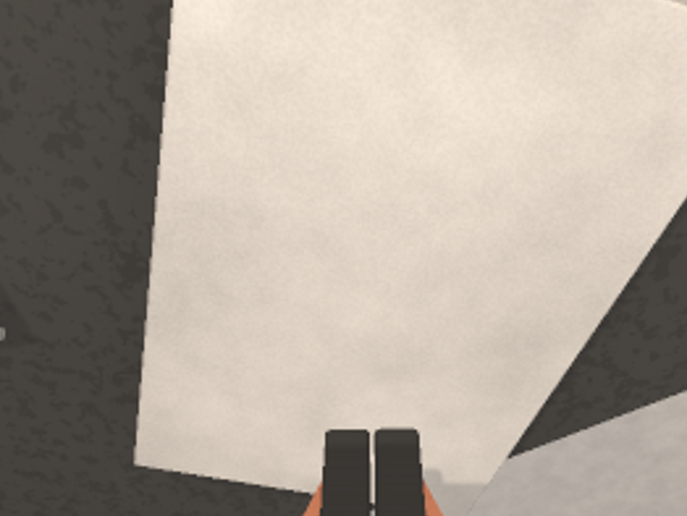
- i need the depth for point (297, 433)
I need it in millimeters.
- Roughly 175 millimeters
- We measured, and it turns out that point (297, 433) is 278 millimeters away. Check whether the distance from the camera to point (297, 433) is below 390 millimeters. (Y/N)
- Y
